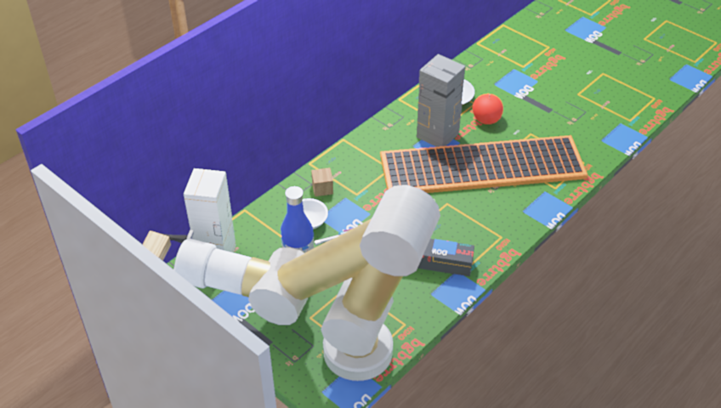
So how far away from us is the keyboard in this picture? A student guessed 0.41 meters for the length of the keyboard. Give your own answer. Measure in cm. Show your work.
Actual span ≈ 43.2 cm
Edge pixels: (384, 173), (580, 157)
Span in pixels = √((580 − 384)² + (173 − 157)²) = 197 px
Focal length ≈ 950 px
Depth = focal length × actual span ÷ span in pixels = 950 × 43.2 ÷ 197 = 208.3 cm
